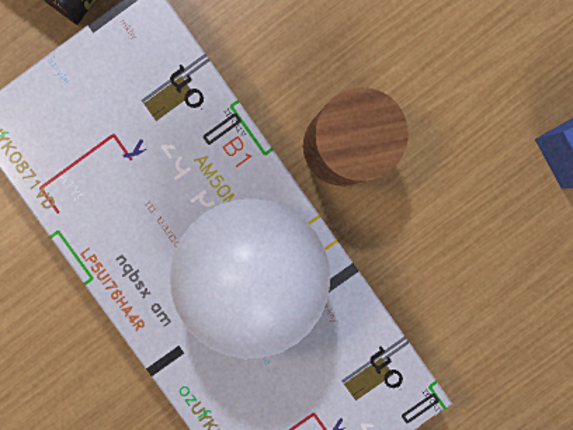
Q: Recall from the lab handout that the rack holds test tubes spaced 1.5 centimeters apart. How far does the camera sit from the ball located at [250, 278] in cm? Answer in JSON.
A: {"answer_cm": 20.6}
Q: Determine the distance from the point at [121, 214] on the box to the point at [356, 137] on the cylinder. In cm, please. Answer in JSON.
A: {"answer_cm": 9.6}
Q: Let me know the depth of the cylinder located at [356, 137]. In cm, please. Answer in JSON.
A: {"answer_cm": 25.5}
